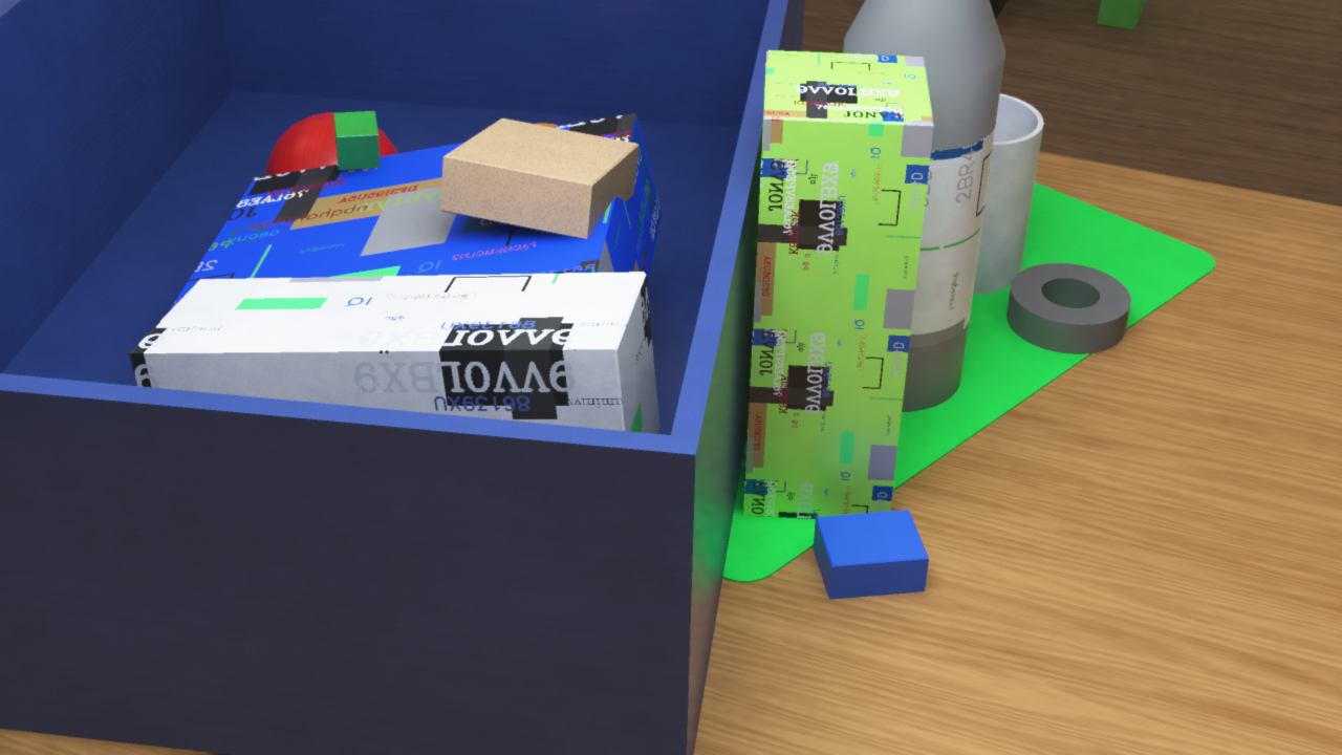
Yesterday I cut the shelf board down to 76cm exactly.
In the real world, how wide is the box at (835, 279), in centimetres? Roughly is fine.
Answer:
7
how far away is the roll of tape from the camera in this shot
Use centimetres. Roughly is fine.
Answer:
94
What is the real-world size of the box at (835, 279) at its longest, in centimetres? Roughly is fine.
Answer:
21
